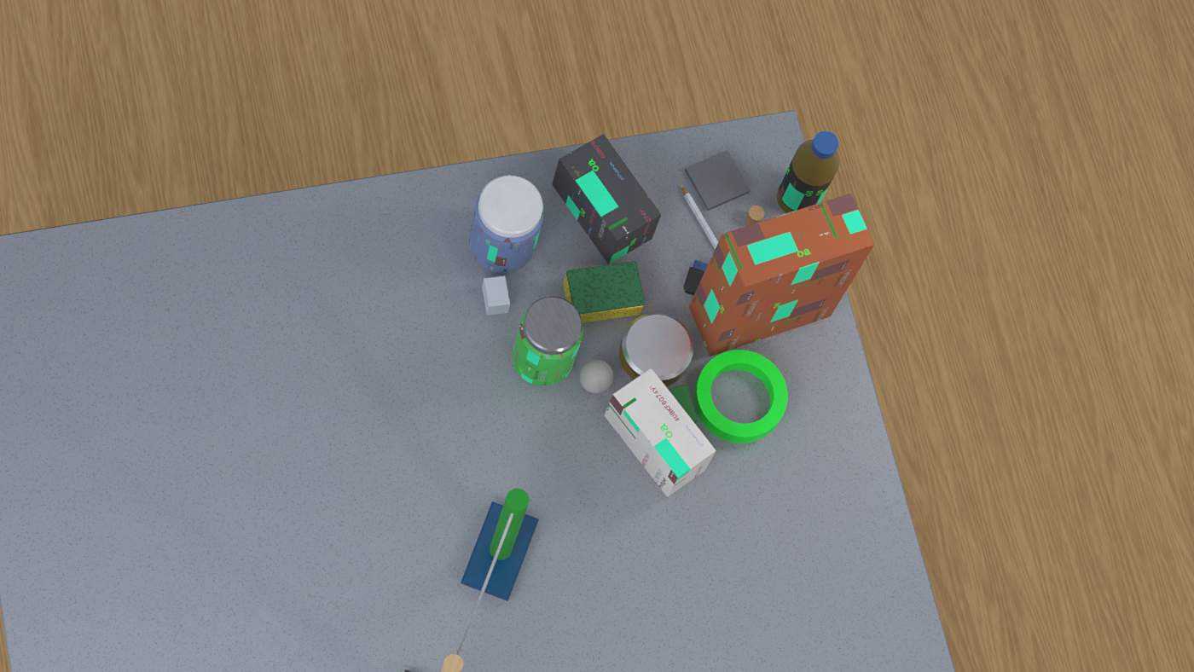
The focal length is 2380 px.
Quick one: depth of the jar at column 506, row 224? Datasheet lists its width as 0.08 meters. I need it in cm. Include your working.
Actual span ≈ 8.0 cm (from the question)
Endpoints: (472, 217), (539, 231)
Apparent span = √((539 − 472)² + (231 − 217)²) = 68 px
Depth = focal length × actual span ÷ apparent span = 2380 × 8.0 ÷ 68 = 280.0 cm
